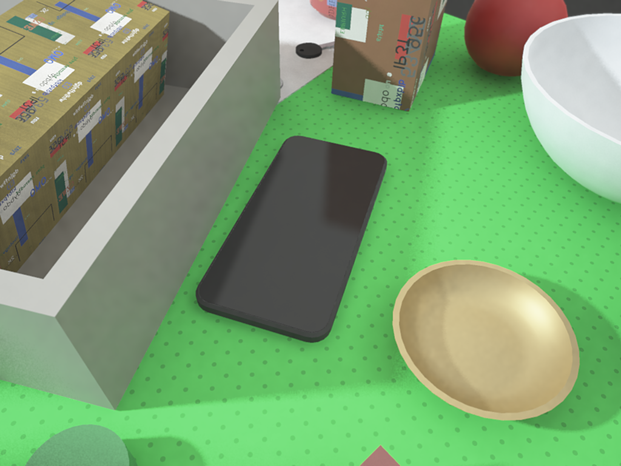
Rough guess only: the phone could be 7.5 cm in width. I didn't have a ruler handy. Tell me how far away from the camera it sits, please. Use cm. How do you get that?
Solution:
True size: about 7.3 cm
Edges: (240, 214), (357, 254)
Apparent size = sqrt((357 - 240)^2 + (254 - 214)^2) = 124 px
Focal length: about 490 px
Depth = focal length * true size / apparent size = 490 * 7.3 / 124 = 28.8 cm
